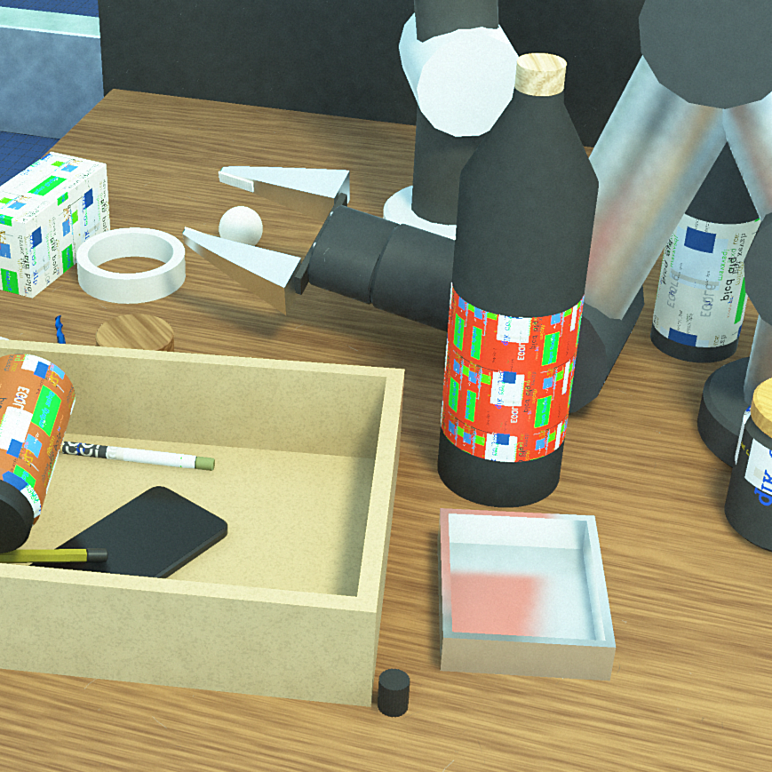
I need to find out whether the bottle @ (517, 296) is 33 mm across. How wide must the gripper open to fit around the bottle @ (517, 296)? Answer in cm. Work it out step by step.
Distance ≈ 99.1 cm
Opposite edges: (452, 271), (584, 288)
Span in the image = √((584 − 452)² + (288 − 271)²) = 133 px
Focal length ≈ 1510 px
Actual span = distance × span in the image / focal length = 99.1 × 133 / 1510 = 8.7 cm
